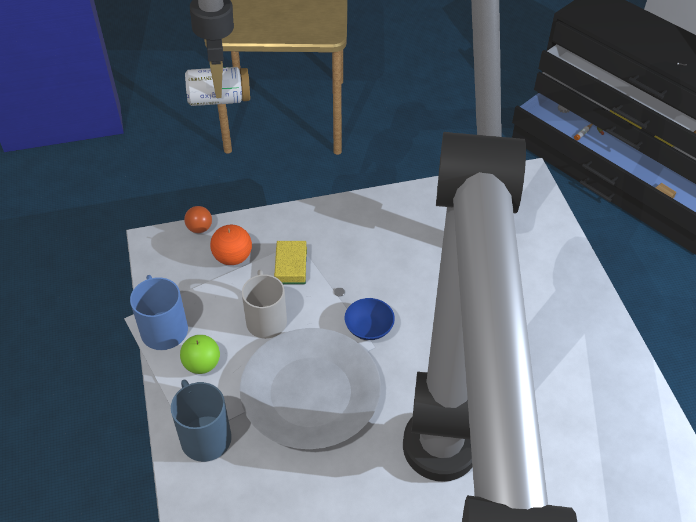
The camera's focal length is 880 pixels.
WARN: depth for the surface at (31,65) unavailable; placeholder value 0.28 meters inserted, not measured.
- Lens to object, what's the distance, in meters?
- 2.82 meters
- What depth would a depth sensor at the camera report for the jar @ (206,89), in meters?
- 1.63 meters
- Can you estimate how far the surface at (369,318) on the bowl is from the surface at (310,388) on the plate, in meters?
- 0.19 meters
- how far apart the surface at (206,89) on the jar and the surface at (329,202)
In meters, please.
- 0.4 meters
